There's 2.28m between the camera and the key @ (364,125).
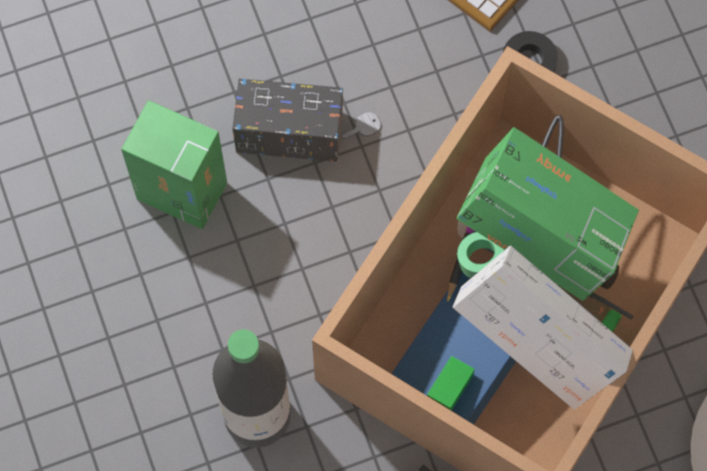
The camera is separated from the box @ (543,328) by 1.99m.
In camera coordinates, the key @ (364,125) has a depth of 2.28m.
